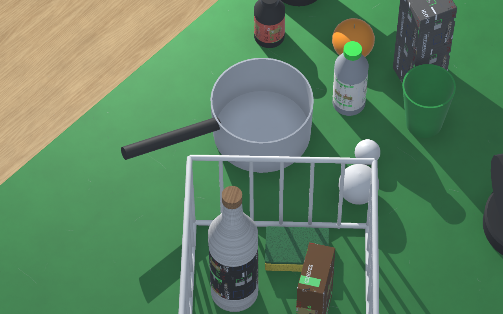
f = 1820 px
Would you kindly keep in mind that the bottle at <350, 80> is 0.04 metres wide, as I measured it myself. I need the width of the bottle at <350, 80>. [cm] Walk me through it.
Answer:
Real span = 4.0 cm (from the question)
Answer: 4.0 cm
